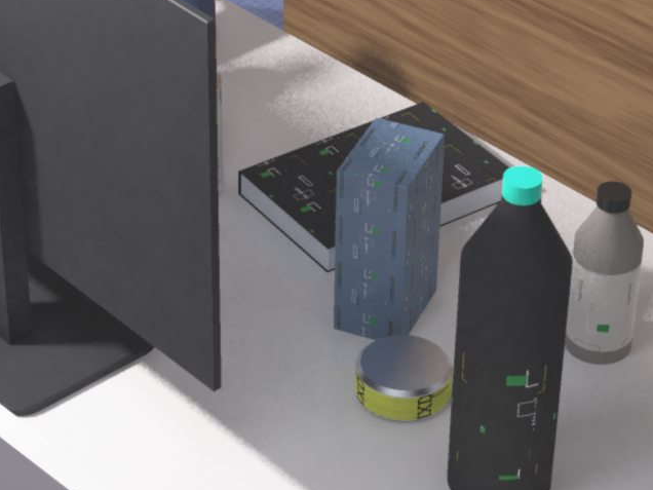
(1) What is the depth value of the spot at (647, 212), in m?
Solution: ~2.54 metres.
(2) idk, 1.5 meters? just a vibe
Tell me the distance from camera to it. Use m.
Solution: ~2.54 metres.
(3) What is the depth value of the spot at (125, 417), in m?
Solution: ~2.03 metres.
